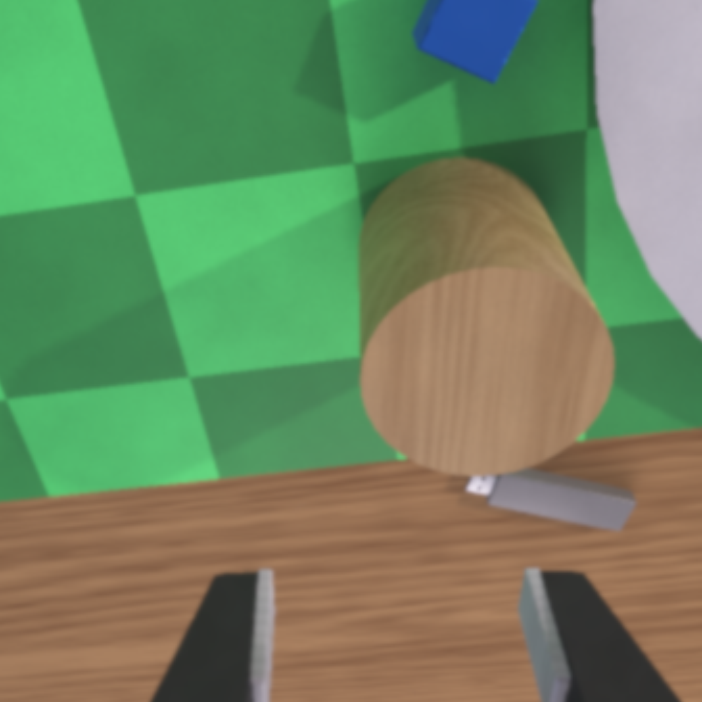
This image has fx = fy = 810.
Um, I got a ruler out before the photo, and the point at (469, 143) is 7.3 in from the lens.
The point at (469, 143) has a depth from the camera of 7.3 in.
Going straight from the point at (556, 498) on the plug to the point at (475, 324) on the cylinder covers 4.3 in.
